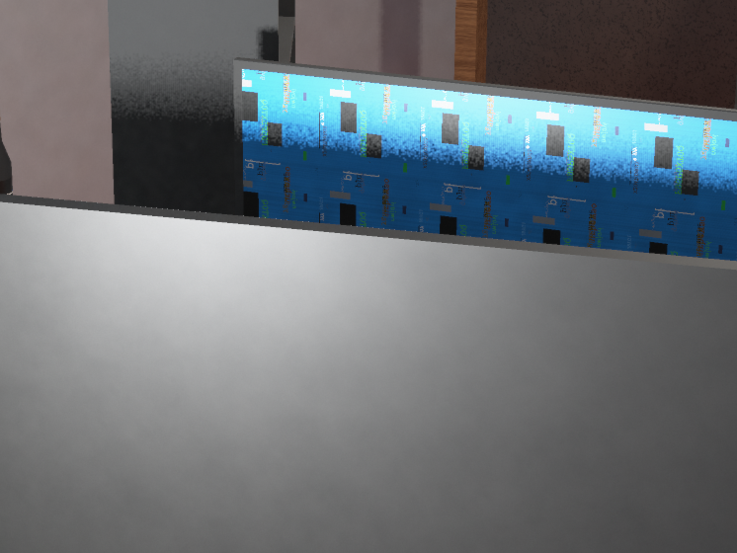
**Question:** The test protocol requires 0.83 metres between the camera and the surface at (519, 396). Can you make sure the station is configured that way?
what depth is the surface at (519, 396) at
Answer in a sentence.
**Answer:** The camera is separated from the surface at (519, 396) by 1.93 metres.

